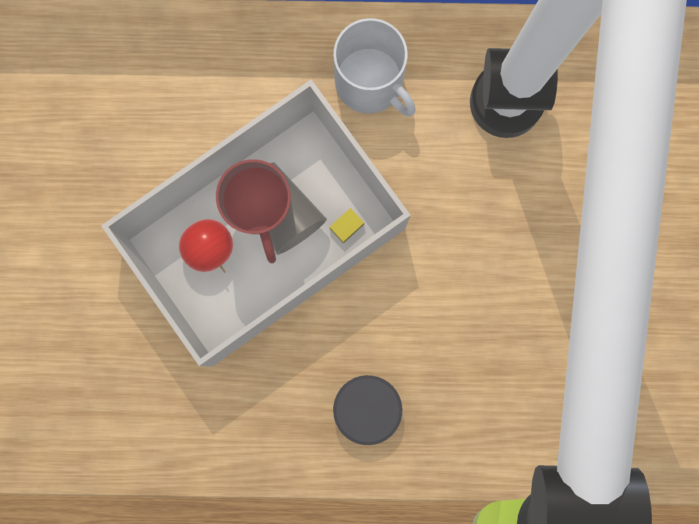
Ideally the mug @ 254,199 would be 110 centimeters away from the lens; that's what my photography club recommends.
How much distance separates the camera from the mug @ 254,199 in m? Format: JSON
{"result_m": 1.24}
